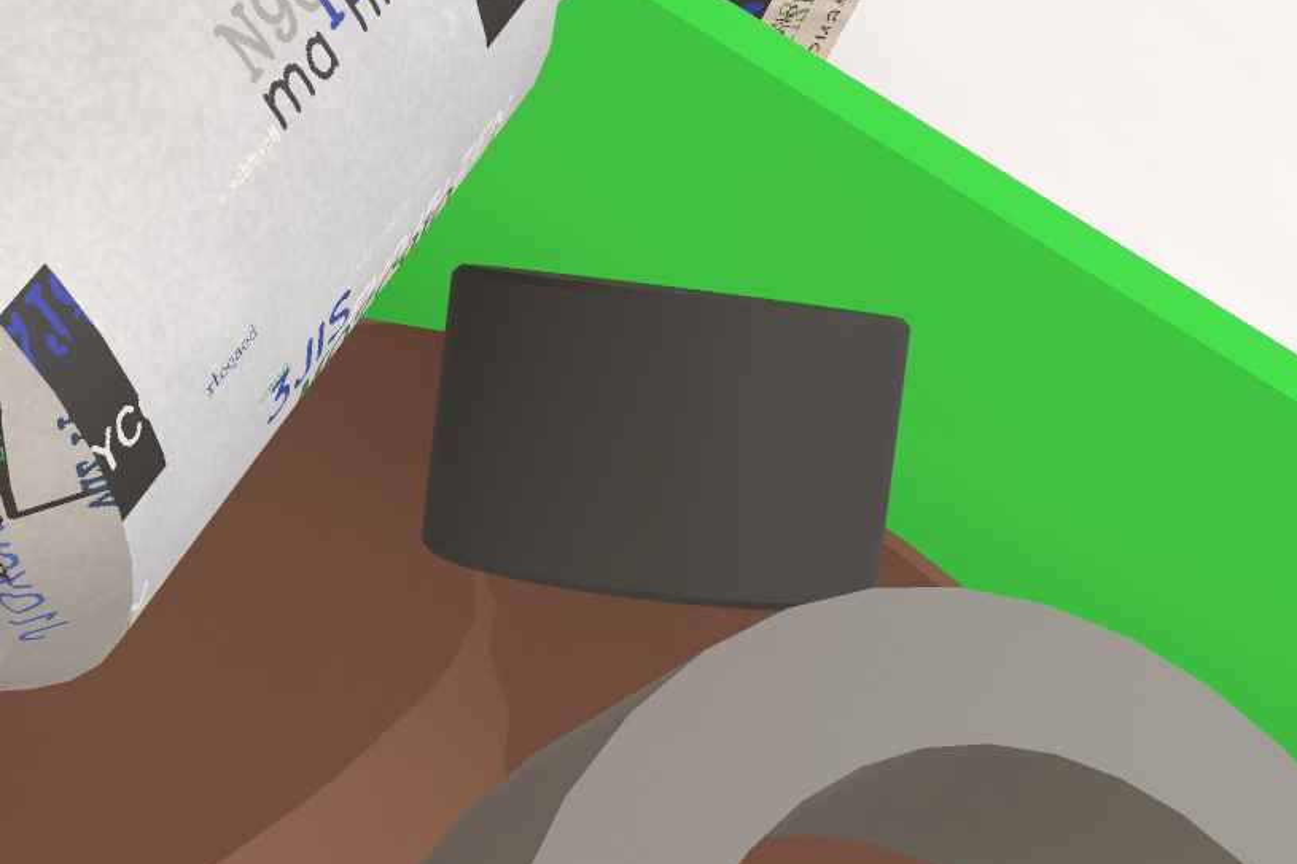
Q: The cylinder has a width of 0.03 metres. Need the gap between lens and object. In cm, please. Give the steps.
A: True size = 3.0 cm (as stated)
Endpoints: (643, 598), (682, 288)
Size in pixels = √((682 − 643)² + (598 − 288)²) = 312 px
Focal length ≈ 2740 px
Distance from the camera = focal length × true size / size in pixels = 2740 × 3.0 / 312 = 26.3 cm
